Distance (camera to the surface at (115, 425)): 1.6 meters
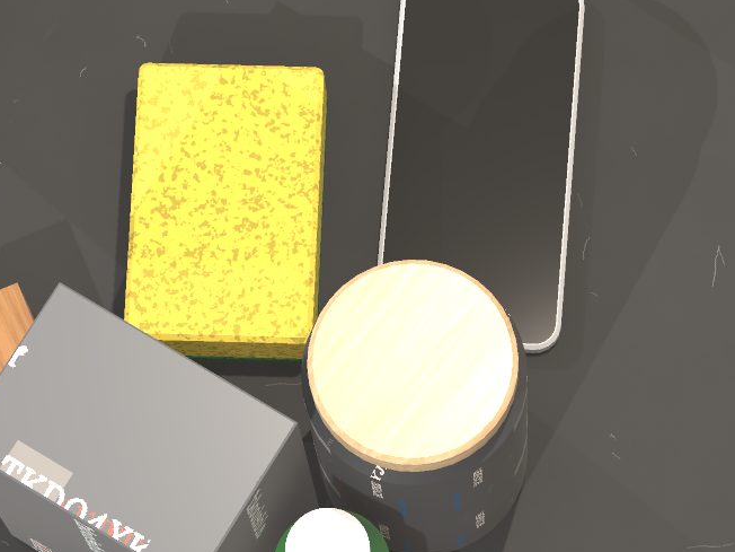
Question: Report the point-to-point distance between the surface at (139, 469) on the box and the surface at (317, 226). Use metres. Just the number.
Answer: 0.2

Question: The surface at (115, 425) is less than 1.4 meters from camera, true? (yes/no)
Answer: No.

